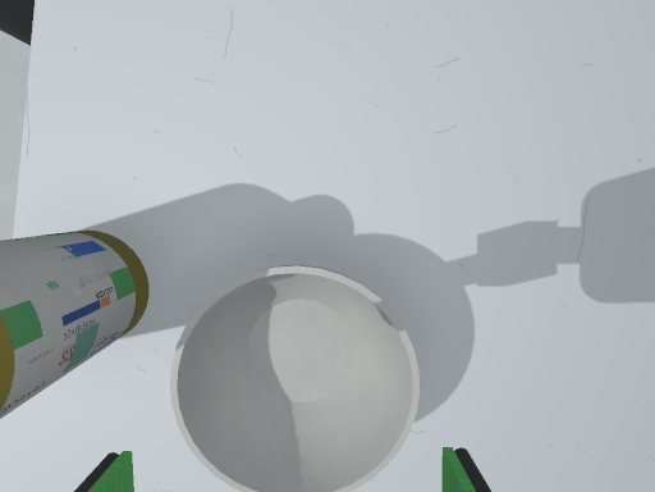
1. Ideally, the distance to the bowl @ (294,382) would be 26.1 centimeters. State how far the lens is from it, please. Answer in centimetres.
Estimated at 21.1 centimeters.
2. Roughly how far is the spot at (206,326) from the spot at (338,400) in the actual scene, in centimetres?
Roughly 8.1 centimeters.
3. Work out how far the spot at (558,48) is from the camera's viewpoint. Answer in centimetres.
Looks like 19.5 centimeters.
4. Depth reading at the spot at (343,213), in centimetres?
20.4 centimeters from the camera.
